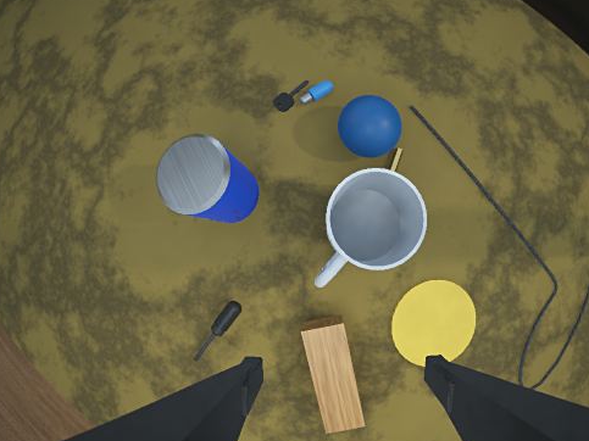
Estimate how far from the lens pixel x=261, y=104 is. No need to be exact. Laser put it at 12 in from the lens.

12 in

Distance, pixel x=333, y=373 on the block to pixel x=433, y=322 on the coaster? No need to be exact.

approx. 4 in

